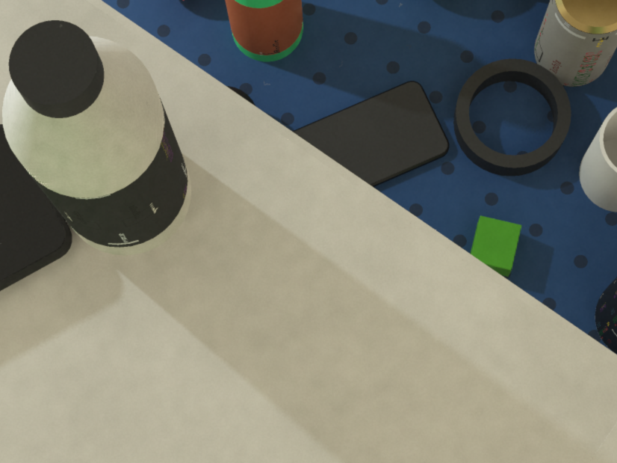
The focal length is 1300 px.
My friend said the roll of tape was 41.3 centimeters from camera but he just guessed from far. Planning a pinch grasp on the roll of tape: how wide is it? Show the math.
Distance from the camera ≈ 112.0 cm
Endpoints: (456, 103), (568, 131)
Size in pixels = sqrt((568 - 456)^2 + (131 - 103)^2) = 115 px
True size = distance from the camera * size in pixels / focal length = 112.0 * 115 / 1300 = 9.9 cm
